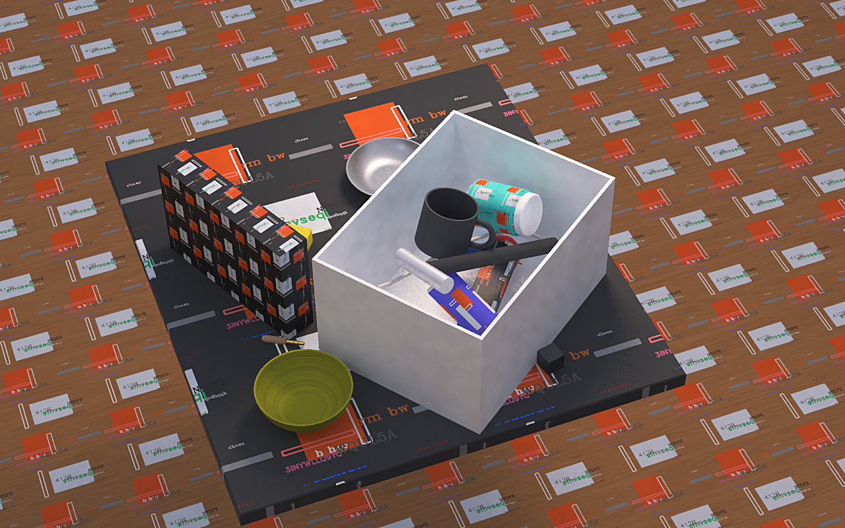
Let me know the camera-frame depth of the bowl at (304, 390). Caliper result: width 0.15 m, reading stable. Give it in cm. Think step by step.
Physical size ≈ 15.0 cm (from the question)
Edge pixels: (253, 390), (352, 390)
Apparent size = 352 − 253 = 99 px
Focal length ≈ 1720 px
Distance from the camera = focal length × physical size / apparent size = 1720 × 15.0 / 99 = 260.6 cm
